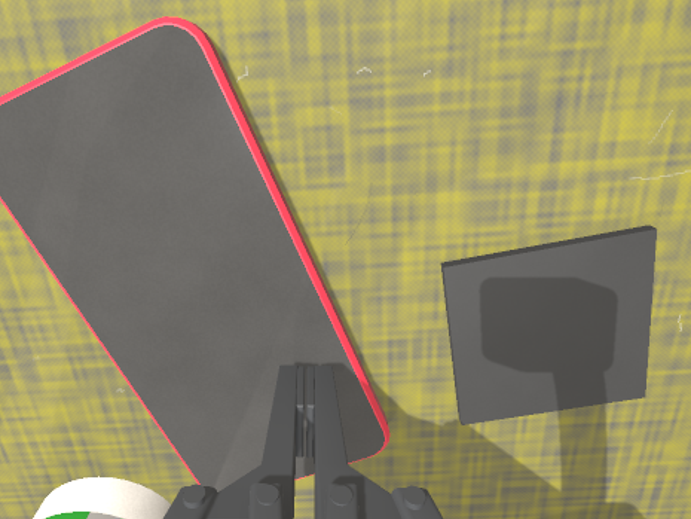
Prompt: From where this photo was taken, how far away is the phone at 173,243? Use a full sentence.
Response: Relative to the camera, the phone at 173,243 sits at a depth of 13.3 centimetres.

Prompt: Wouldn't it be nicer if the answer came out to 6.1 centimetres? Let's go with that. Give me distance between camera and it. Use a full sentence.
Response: Relative to the camera, the phone at 173,243 sits at a depth of 13.3 centimetres.

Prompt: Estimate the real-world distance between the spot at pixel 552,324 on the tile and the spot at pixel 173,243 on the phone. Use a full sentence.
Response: Taking depth into account, the spot at pixel 552,324 on the tile and the spot at pixel 173,243 on the phone are 12.1 centimetres apart.

